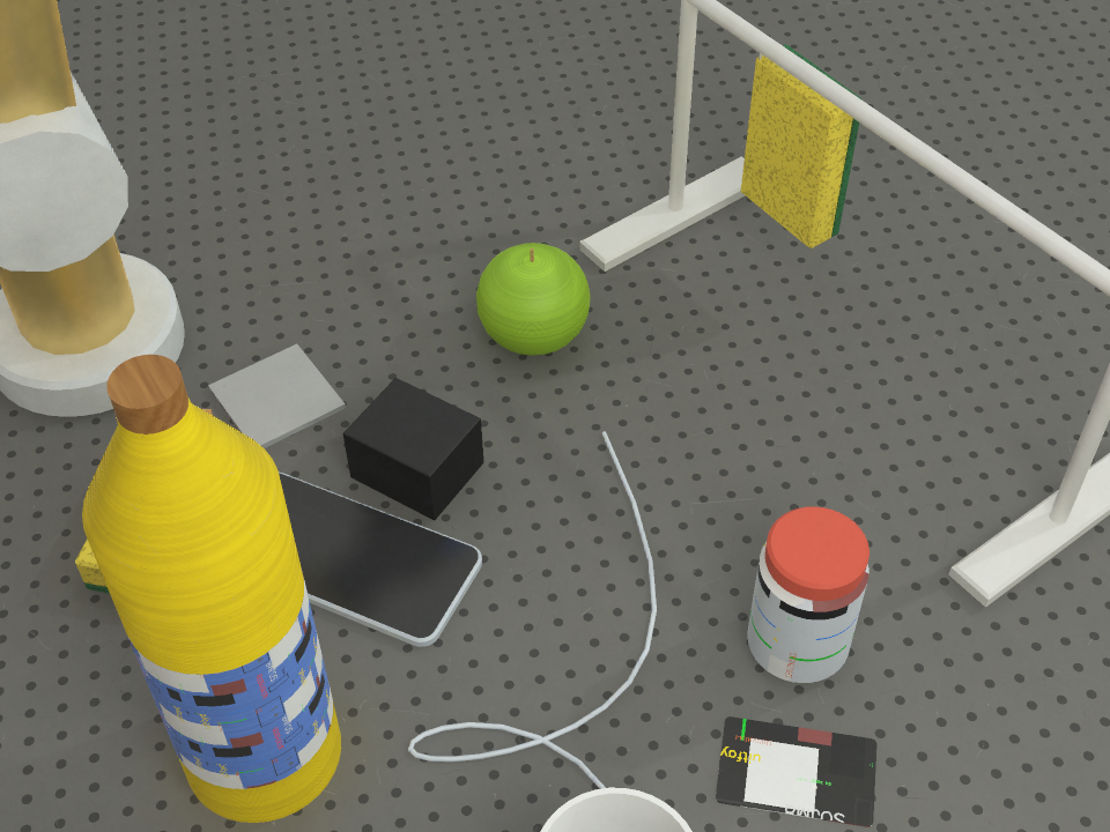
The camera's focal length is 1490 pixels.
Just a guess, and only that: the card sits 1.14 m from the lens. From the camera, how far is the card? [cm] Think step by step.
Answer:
True span ~ 8.5 cm
Edge pixels: (721, 759), (874, 783)
Apparent span = sqrt((874 - 721)**2 + (783 - 759)**2) = 155 px
Depth = focal length * true span / apparent span = 1490 * 8.5 / 155 = 81.7 cm
